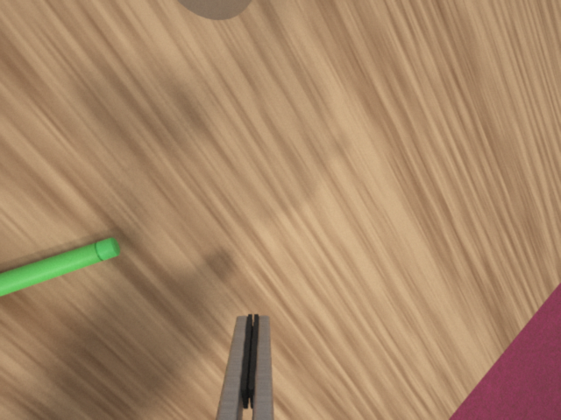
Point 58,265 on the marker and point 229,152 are 11.4 centimetres apart.
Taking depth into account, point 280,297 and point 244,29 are 18.6 centimetres apart.
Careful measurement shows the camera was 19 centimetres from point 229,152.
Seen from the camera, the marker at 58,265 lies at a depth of 15.2 centimetres.
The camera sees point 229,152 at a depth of 19 centimetres.
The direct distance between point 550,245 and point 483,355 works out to 15.5 centimetres.
